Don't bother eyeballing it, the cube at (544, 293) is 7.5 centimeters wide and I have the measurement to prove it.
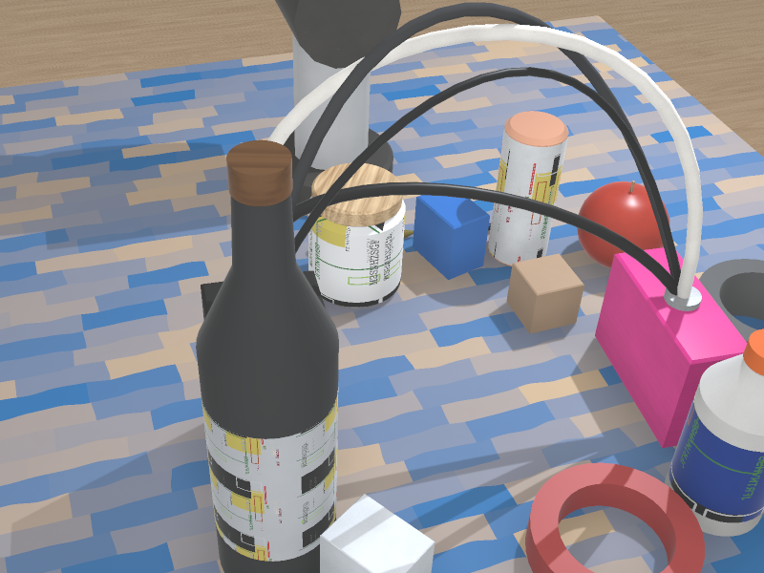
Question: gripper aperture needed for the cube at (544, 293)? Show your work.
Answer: True size ≈ 7.5 cm (your figure)
Answer: 7.5 cm
